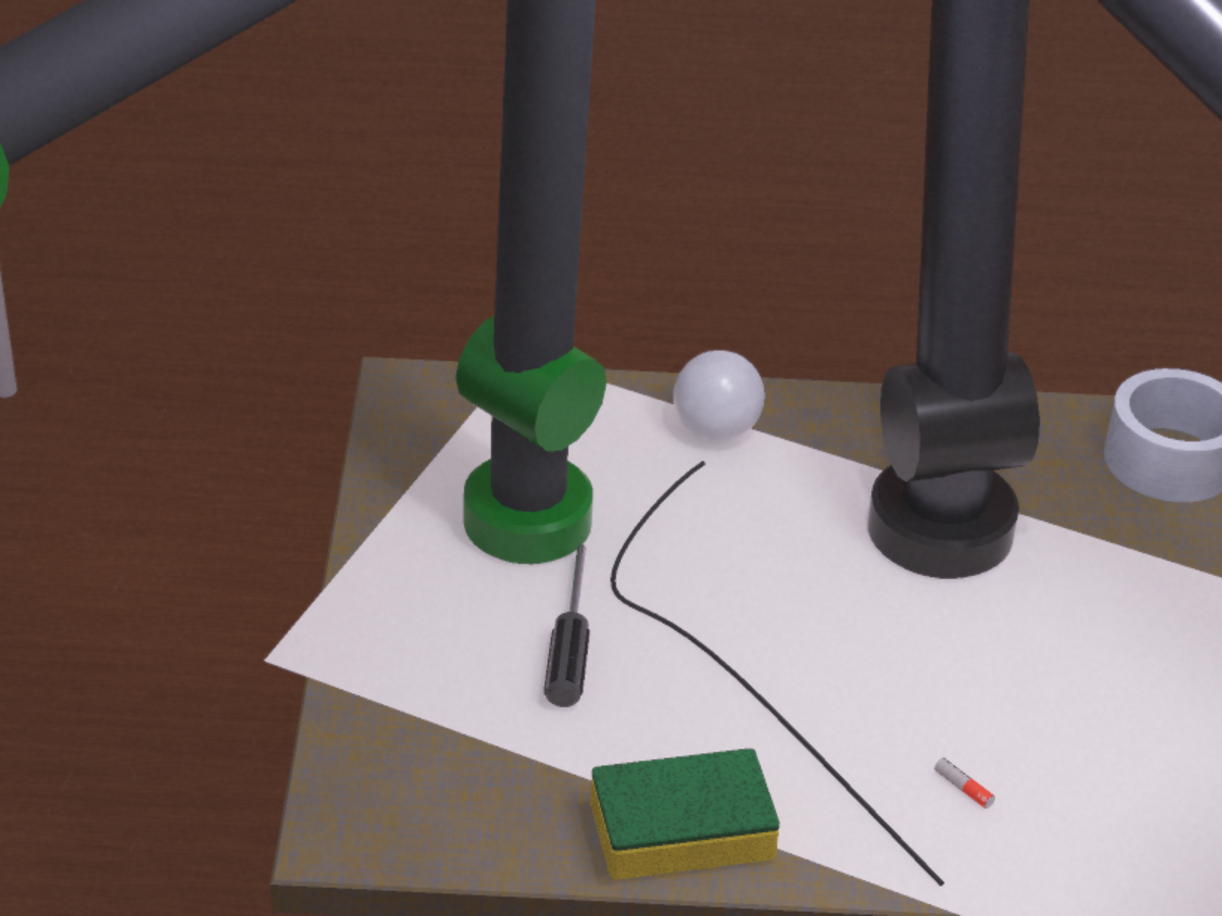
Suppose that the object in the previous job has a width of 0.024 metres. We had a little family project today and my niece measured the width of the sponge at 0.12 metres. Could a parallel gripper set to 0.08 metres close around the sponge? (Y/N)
N
